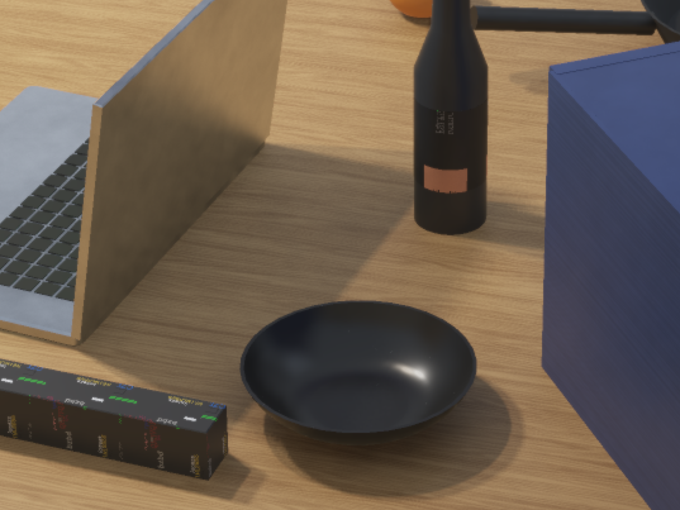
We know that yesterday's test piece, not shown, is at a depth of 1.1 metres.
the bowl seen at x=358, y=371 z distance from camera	2.15 metres
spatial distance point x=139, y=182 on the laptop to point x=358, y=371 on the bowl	0.22 metres
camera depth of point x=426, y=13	2.64 metres
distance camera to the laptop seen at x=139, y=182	2.19 metres
